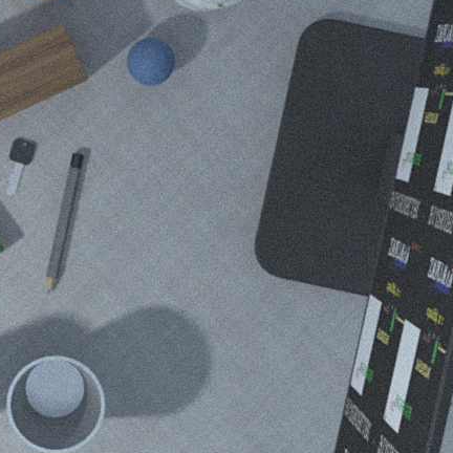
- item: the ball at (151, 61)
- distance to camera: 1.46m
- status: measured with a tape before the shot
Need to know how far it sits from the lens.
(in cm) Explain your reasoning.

Depth ≈ 146.0 cm (as stated)
So the depth is 146.0 cm.
